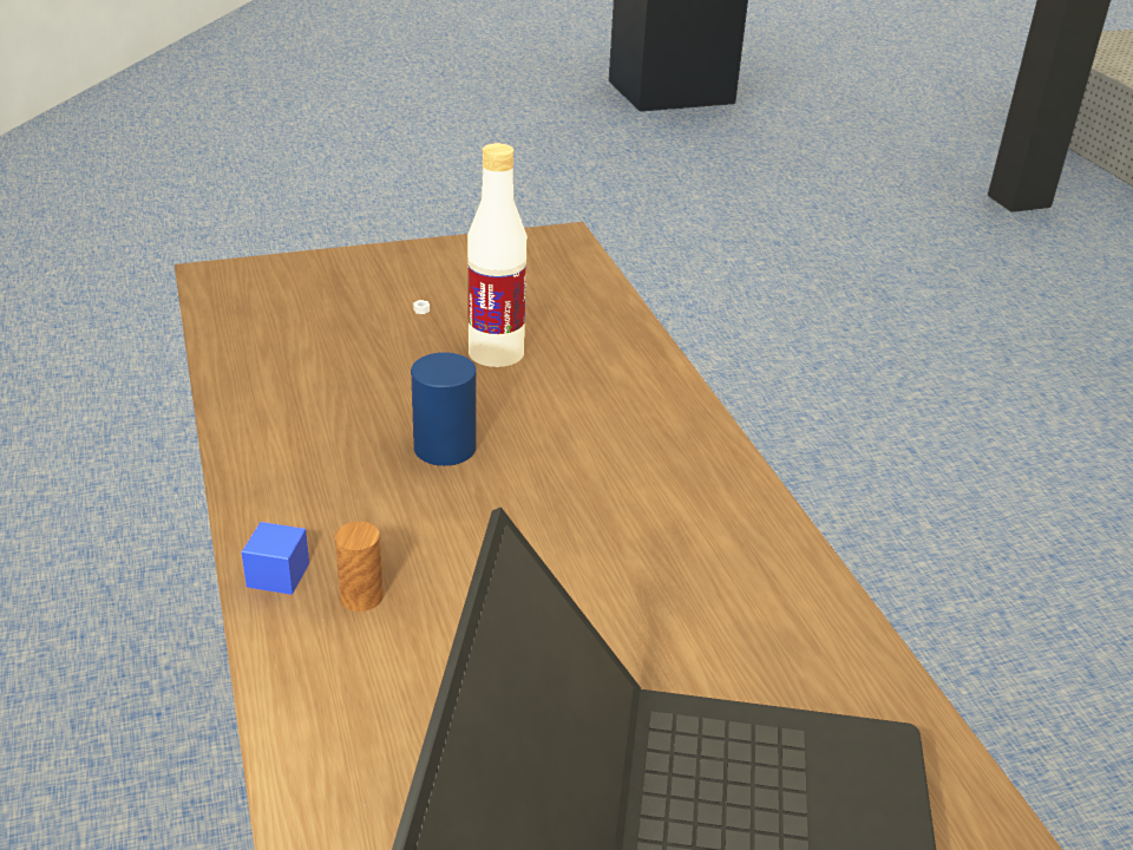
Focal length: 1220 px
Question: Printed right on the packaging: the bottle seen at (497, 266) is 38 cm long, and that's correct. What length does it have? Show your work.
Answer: Physical size = 38.0 cm (as stated)
There's nothing to calculate: the length is 38.0 cm.
